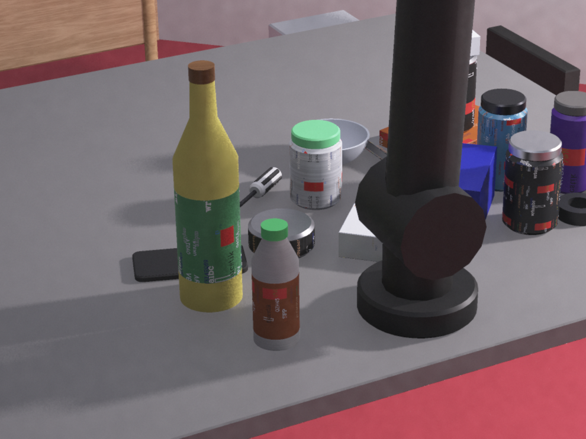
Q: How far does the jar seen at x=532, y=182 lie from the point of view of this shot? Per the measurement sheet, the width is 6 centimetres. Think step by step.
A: Physical size: about 6.0 cm (from the question)
Edges: (504, 181), (560, 184)
Size in the image = sqrt((560 - 504)^2 + (184 - 181)^2) = 56 px
Focal length: about 1500 px
Distance from the camera = focal length * physical size / size in the image = 1500 * 6.0 / 56 = 160.7 cm
